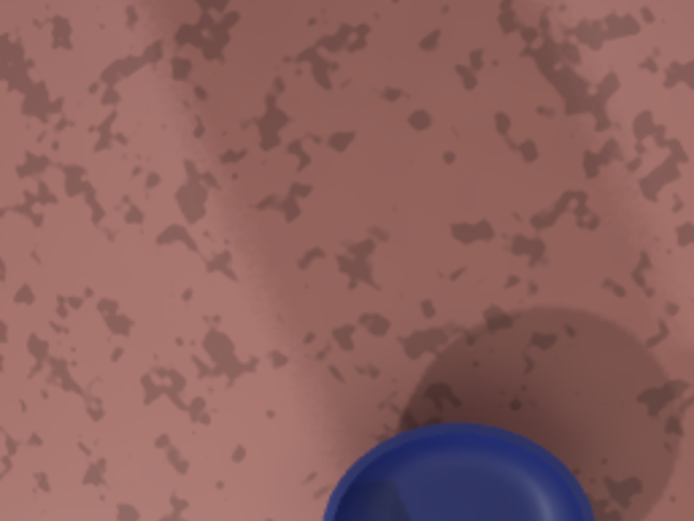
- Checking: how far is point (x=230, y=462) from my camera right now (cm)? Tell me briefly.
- That's 22.3 centimetres.
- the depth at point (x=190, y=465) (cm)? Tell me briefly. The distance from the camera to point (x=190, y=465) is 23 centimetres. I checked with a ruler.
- Using the given value, 23 centimetres.
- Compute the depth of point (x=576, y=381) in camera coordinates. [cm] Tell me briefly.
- Depth: 20.7 centimetres.
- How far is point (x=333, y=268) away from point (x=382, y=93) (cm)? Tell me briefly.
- I get 5.1 centimetres.
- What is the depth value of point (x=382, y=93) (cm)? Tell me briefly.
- The depth is 20.4 centimetres.
